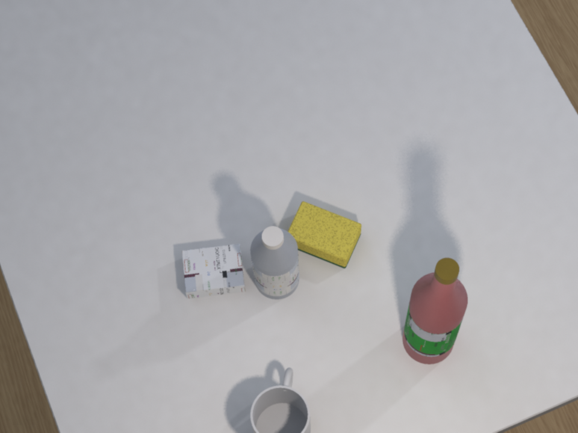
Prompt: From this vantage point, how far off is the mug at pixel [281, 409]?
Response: 5.7ft

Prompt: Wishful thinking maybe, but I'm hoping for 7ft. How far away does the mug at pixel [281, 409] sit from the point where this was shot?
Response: 5.7ft

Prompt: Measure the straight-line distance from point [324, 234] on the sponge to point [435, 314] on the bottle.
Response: 0.9ft

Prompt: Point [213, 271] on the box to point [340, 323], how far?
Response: 0.7ft

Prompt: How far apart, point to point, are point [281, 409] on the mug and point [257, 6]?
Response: 2.2ft

